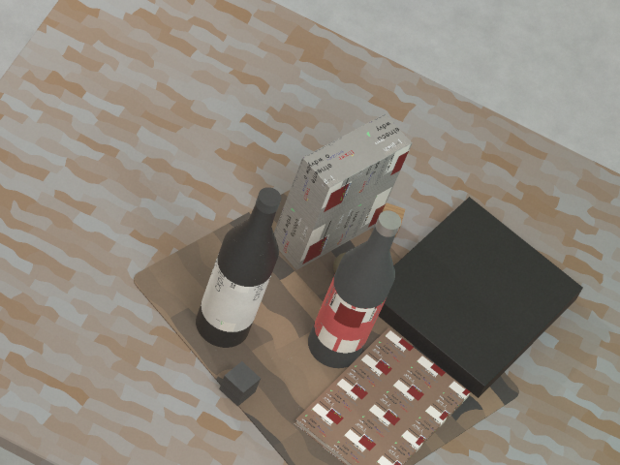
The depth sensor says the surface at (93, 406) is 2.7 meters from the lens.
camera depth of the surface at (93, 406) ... 2.7 meters
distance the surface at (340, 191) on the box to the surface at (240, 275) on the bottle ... 0.2 meters
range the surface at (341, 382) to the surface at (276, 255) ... 0.2 meters
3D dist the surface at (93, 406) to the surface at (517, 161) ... 0.7 meters
